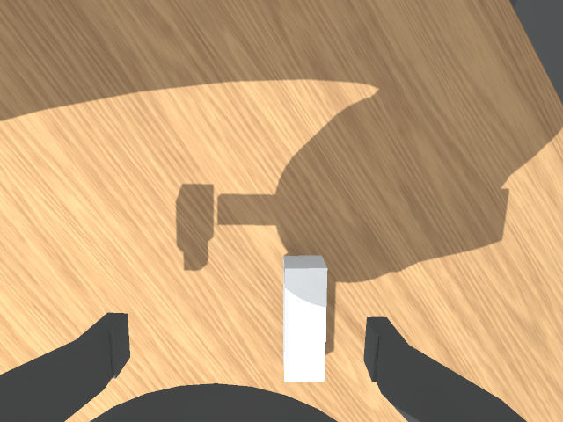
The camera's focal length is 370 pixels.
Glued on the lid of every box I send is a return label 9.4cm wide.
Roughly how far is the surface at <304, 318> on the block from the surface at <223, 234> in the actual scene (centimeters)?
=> 6.4
